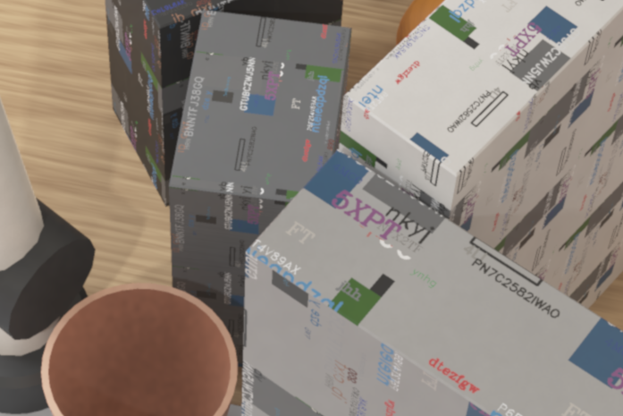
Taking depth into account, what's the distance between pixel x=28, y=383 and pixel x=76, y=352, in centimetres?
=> The segment joining pixel x=28, y=383 and pixel x=76, y=352 has a length of 5.8 cm.
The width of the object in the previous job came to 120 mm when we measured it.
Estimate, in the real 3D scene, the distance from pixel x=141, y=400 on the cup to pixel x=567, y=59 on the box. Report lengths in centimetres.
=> The vector from pixel x=141, y=400 on the cup to pixel x=567, y=59 on the box has a length of 32.4 cm.
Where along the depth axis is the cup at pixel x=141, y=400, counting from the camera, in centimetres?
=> Measured from the camera, the cup at pixel x=141, y=400 is 99.3 cm away.
